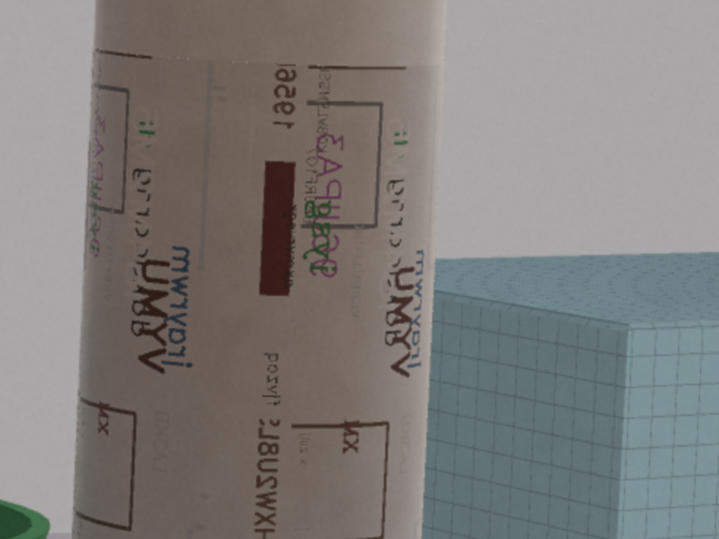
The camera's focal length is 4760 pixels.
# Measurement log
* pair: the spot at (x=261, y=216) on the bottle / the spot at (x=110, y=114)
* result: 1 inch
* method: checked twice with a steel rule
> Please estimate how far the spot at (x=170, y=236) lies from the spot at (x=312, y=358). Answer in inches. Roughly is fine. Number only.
1
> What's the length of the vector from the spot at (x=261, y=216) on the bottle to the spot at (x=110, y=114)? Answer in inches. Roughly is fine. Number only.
1
